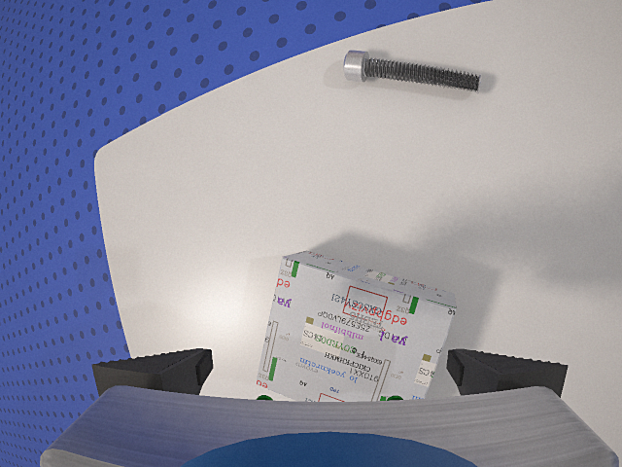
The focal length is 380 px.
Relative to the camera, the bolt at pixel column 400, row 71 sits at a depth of 19.4 cm.
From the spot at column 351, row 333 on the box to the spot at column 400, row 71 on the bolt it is 14.2 cm.
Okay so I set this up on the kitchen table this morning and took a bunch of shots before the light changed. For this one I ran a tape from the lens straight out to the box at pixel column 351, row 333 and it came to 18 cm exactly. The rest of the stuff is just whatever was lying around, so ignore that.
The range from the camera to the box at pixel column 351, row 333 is 18 cm.
